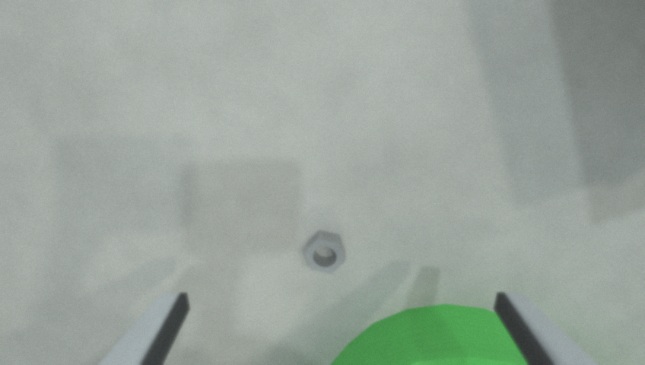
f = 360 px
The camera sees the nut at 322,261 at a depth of 13.2 cm.
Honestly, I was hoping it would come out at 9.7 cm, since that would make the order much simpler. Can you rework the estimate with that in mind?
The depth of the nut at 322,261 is 13.2 cm.
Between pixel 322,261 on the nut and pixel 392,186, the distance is 3.7 cm.
